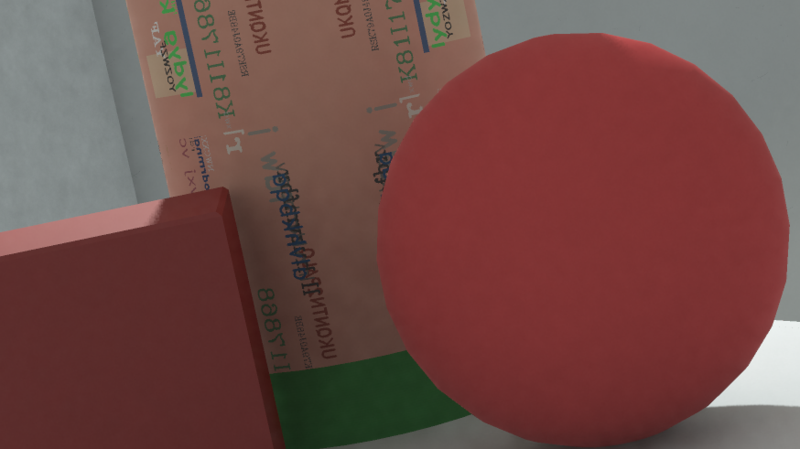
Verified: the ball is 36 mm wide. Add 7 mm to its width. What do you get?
43 mm.
